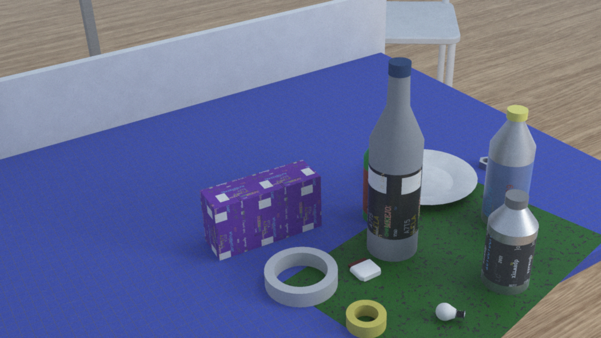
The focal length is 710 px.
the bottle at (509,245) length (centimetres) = 15.1
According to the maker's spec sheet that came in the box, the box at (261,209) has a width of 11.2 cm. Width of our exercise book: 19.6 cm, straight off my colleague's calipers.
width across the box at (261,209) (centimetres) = 11.2
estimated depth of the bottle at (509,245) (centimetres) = 97.1
